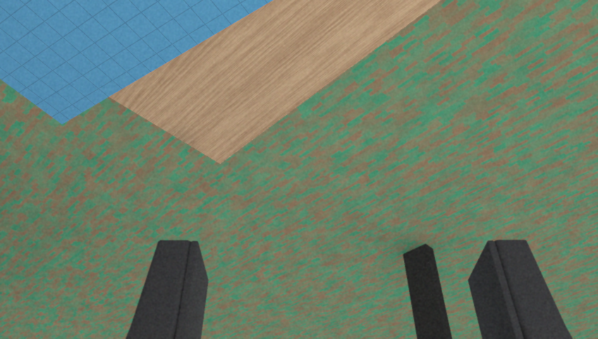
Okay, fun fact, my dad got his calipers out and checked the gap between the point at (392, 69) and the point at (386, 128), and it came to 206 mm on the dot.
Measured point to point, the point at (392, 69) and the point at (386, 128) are 206 mm apart.
